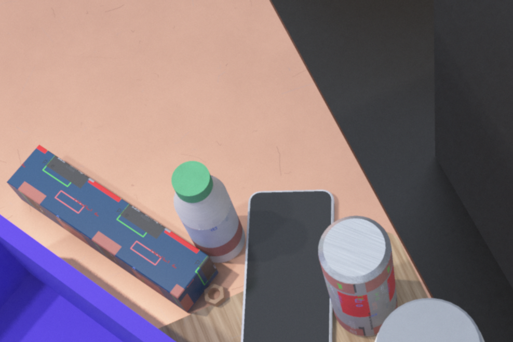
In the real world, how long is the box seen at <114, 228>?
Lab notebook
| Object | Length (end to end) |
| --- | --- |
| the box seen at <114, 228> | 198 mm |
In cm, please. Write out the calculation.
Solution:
Physical size = 19.8 cm (as stated)
There's nothing to calculate: the length is 19.8 cm.
